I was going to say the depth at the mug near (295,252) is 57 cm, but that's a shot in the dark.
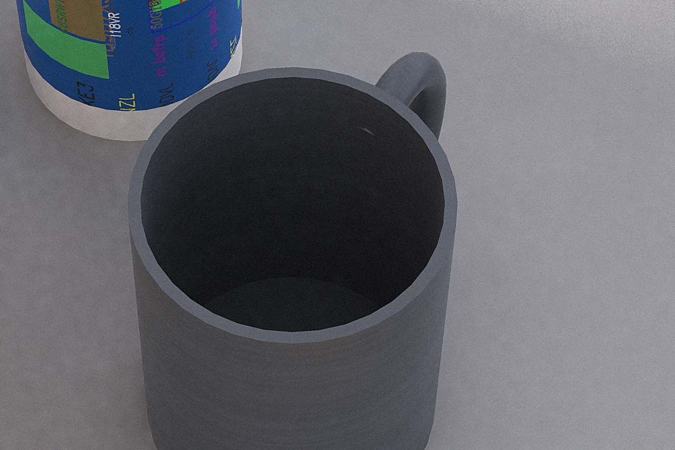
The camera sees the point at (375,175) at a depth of 61 cm.
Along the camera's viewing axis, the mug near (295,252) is 66 cm out.
